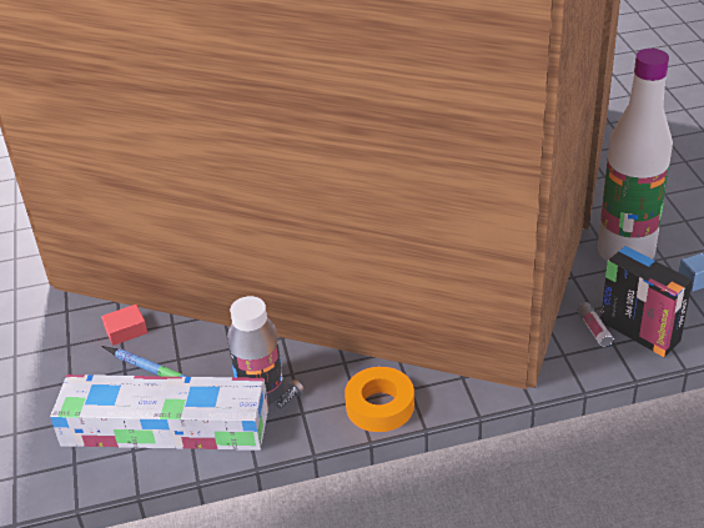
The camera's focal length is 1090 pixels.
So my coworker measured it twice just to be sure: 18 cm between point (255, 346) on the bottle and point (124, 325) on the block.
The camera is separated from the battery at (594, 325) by 104.1 cm.
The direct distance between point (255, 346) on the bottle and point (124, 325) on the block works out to 18 cm.
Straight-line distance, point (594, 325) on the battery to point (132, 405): 43.7 cm.
